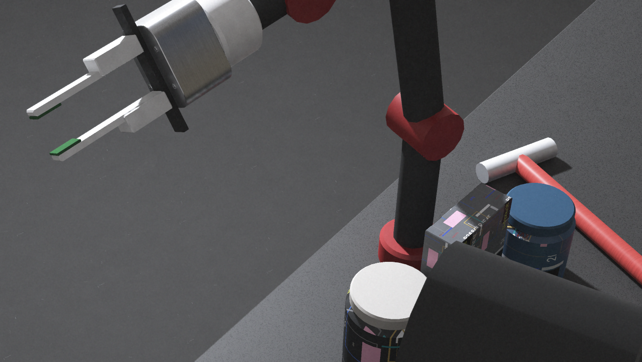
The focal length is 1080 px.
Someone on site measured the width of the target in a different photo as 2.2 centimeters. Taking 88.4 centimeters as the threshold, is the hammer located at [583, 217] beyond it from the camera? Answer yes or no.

Yes

